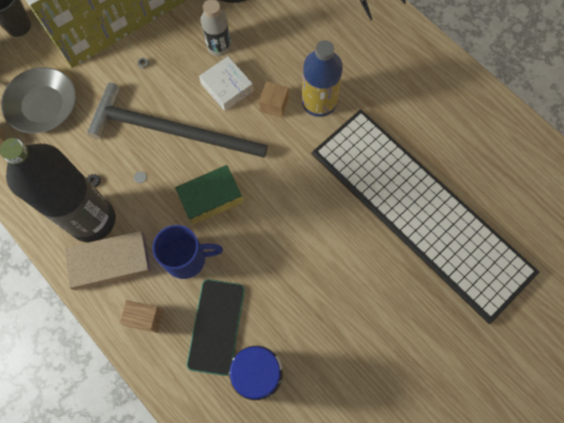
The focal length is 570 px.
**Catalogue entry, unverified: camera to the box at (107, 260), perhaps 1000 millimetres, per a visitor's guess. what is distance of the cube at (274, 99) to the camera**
Approx. 1050 millimetres.

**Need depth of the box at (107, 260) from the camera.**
Approx. 978 millimetres.

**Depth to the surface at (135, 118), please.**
Approx. 1063 millimetres.

